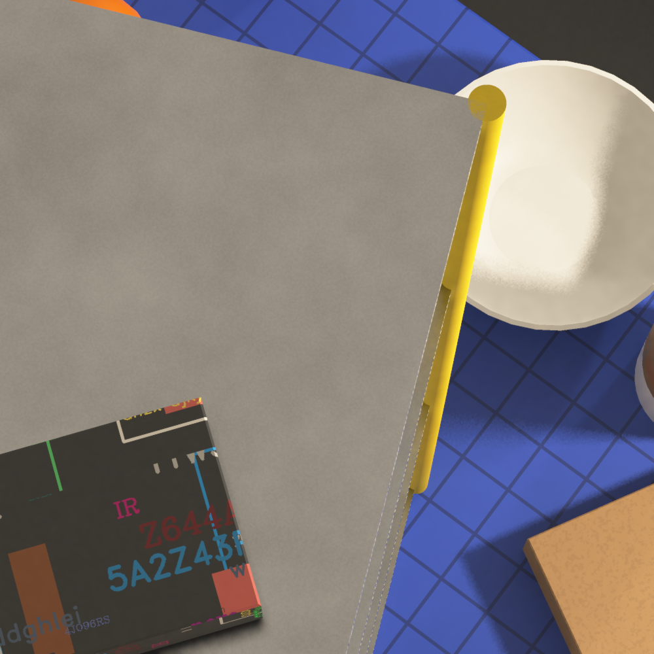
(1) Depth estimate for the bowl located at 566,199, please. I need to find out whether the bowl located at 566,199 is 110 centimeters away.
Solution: 166.2 centimeters
